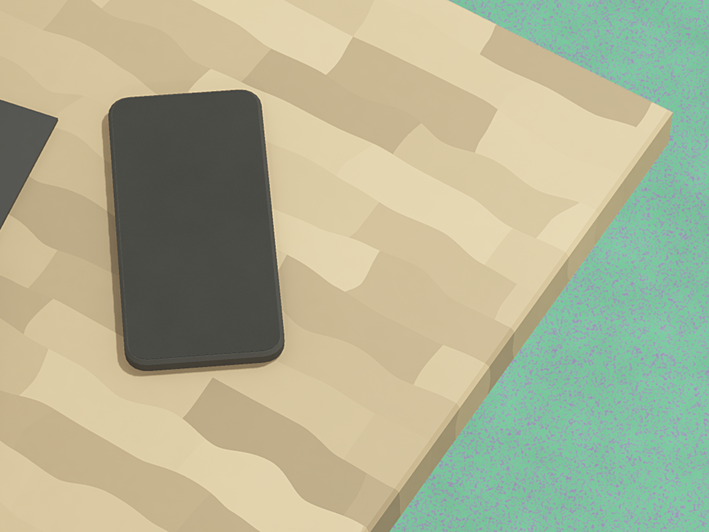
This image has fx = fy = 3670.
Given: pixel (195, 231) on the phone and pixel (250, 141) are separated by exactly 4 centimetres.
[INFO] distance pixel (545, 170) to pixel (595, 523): 67 centimetres
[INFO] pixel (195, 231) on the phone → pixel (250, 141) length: 4 centimetres
